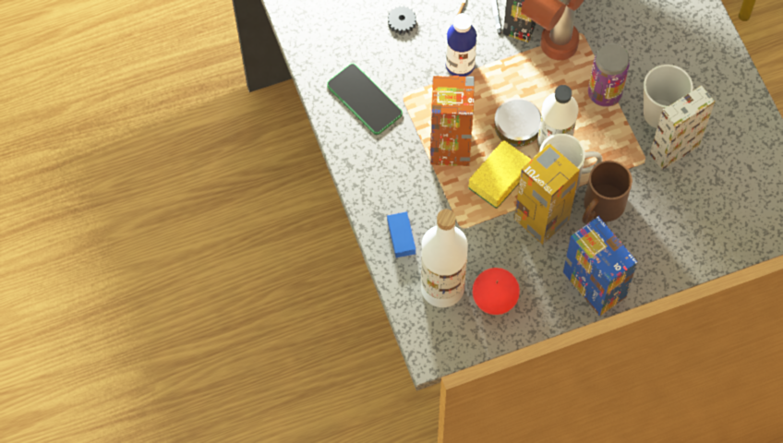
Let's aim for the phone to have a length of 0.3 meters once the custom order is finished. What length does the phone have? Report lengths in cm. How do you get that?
Depth ≈ 321.2 cm
Endpoints: (339, 73), (391, 125)
Size in the image = √((391 - 339)² + (125 - 73)²) = 74 px
Focal length ≈ 1760 px
True size = depth × size in the image / focal length = 321.2 × 74 / 1760 = 13.5 cm
